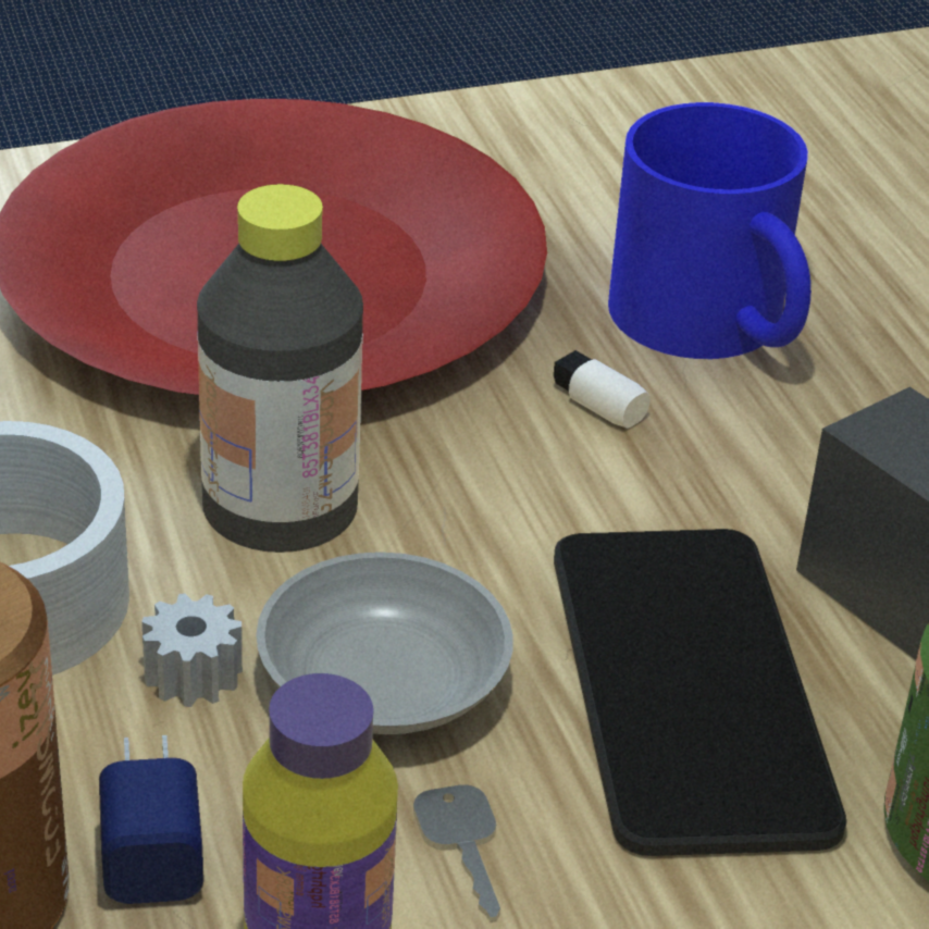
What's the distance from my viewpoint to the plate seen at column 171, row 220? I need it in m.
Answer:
Maybe 1.048 metres.
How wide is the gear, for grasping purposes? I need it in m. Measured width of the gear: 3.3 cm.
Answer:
0.033 metres
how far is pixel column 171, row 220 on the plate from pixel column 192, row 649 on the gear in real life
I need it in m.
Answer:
0.296 metres
